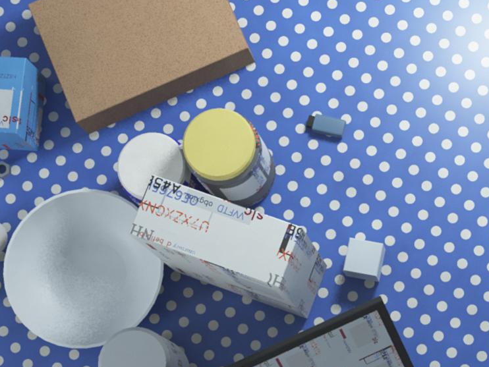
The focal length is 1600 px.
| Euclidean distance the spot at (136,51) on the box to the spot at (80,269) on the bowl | 24 centimetres |
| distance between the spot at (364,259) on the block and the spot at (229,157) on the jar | 19 centimetres |
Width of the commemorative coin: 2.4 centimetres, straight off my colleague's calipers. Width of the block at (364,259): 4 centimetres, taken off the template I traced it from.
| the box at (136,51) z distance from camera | 173 centimetres |
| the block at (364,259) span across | 4 centimetres |
